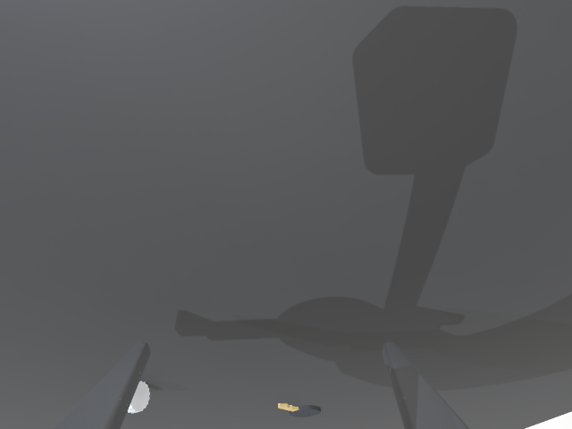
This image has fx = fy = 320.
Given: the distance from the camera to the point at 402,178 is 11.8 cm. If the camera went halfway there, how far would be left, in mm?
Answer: 59 mm
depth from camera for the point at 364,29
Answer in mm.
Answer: ~82 mm
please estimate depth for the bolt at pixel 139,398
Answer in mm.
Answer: ~240 mm
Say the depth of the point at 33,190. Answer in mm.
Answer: ~111 mm
